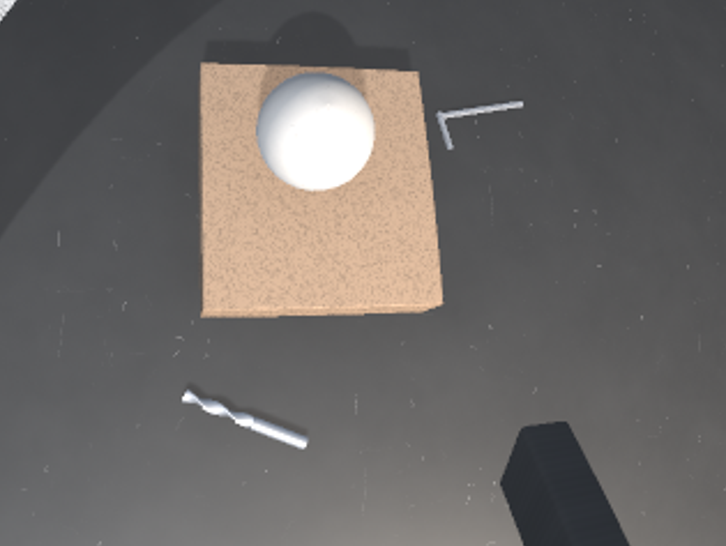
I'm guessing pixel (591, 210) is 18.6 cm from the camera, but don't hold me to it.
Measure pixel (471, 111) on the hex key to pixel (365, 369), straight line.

About 20 cm.

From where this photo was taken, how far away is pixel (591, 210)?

About 49.9 cm from the camera.

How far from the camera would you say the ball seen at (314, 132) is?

Close to 34 cm.

